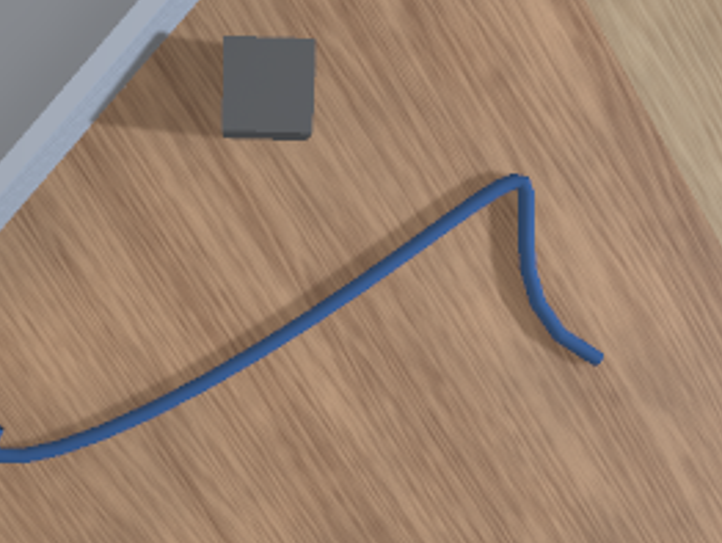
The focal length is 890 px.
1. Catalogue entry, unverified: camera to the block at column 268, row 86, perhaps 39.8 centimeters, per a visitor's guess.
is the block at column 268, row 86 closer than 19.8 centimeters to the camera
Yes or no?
No.
